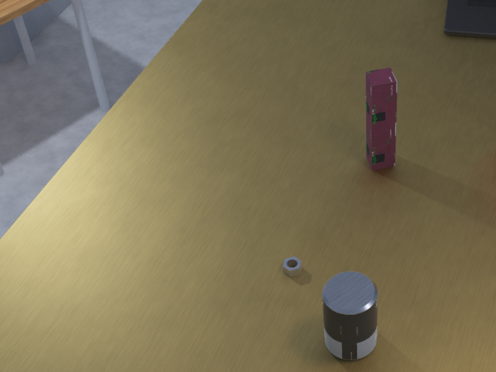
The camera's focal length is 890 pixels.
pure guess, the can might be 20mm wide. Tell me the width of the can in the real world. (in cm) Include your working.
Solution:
Distance ≈ 118.6 cm
Edge pixels: (323, 315), (377, 315)
Size in pixels = 377 - 323 = 54 px
Physical size = distance × size in pixels / focal length = 118.6 × 54 / 890 = 7.2 cm
